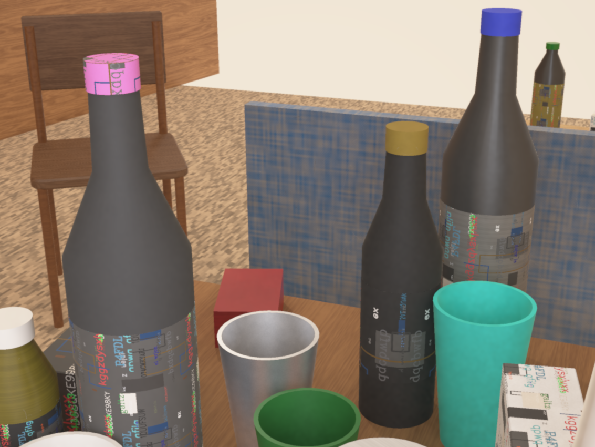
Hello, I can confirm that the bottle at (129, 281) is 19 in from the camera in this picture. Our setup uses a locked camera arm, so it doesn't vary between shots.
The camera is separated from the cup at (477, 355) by 23.1 in.
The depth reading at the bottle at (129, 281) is 19 in.
